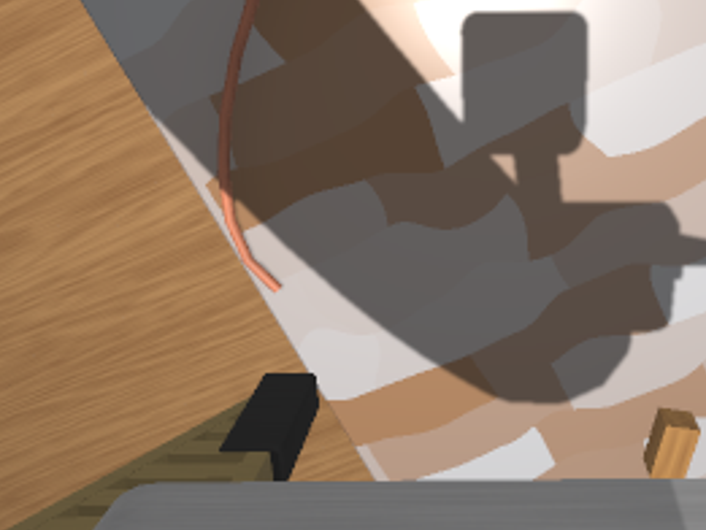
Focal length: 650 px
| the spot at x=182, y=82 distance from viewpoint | 321 millimeters |
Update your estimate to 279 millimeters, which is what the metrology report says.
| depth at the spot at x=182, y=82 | 279 millimeters |
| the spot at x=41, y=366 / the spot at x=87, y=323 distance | 101 millimeters |
